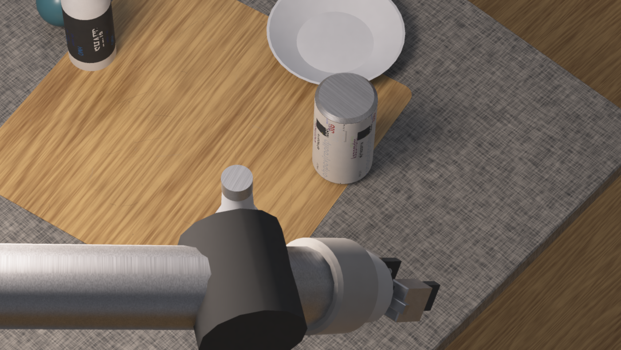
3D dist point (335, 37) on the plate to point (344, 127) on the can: 0.2 meters
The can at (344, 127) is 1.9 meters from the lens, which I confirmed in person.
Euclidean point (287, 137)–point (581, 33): 1.1 meters
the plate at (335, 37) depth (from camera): 2.1 meters
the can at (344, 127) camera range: 1.9 meters
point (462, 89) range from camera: 2.1 meters
